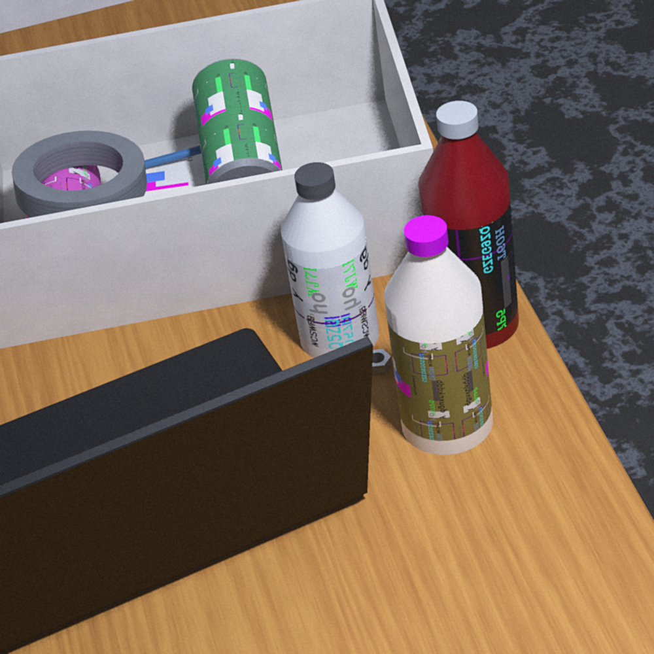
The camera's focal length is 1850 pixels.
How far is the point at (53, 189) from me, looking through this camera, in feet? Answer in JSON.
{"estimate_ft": 5}
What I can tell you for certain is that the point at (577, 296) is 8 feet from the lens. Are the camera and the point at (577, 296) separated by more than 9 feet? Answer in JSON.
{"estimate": false}
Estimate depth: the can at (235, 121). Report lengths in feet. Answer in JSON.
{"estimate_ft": 5}
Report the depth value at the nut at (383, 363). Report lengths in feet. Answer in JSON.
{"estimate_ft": 5}
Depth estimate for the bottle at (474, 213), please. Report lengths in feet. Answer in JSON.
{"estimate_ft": 4}
